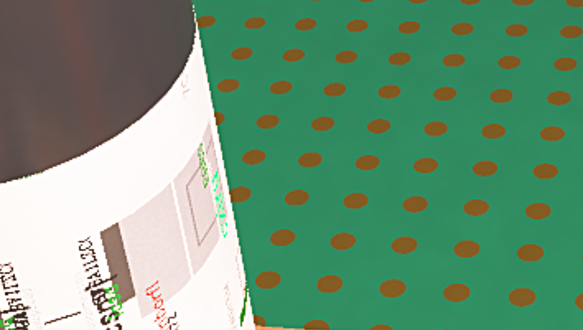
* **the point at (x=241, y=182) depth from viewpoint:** 1621 mm.
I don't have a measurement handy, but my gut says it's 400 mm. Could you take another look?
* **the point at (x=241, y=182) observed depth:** 1621 mm.
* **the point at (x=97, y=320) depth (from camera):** 352 mm.
